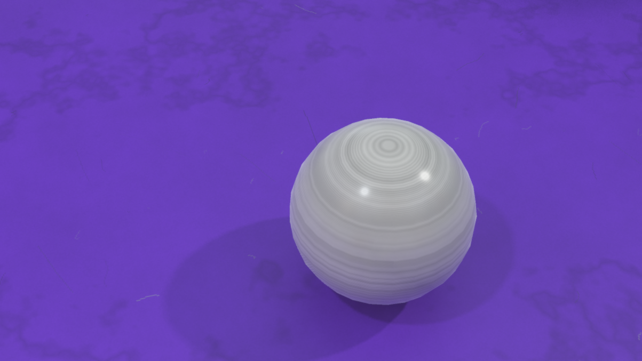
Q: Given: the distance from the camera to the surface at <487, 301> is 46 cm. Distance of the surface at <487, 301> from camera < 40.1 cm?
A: no
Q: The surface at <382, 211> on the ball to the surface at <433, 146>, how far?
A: 4.3 cm
